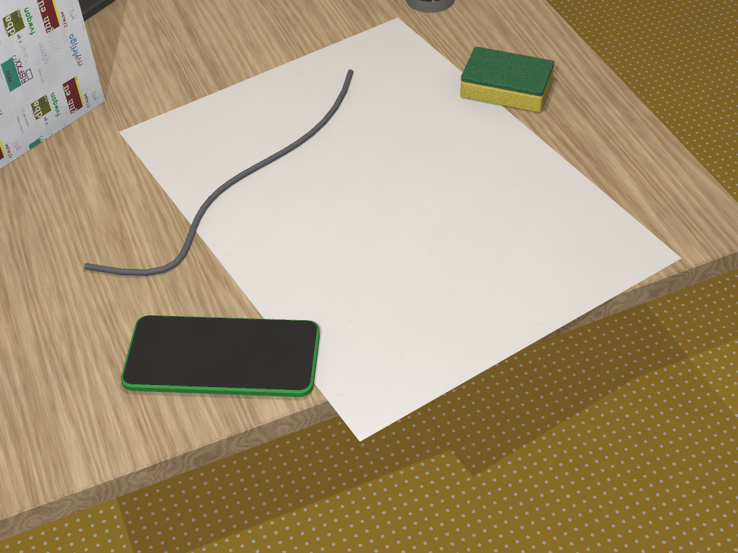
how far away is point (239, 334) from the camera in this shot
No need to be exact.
Seen from the camera, point (239, 334) lies at a depth of 92 cm.

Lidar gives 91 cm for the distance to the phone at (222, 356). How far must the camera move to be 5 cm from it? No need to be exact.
That would be 86 cm.

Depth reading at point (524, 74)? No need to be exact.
The camera sees point (524, 74) at a depth of 112 cm.

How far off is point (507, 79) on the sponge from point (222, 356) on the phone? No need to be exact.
The direct distance between point (222, 356) on the phone and point (507, 79) on the sponge works out to 43 cm.

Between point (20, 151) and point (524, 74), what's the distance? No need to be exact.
Point (20, 151) and point (524, 74) are 52 cm apart.

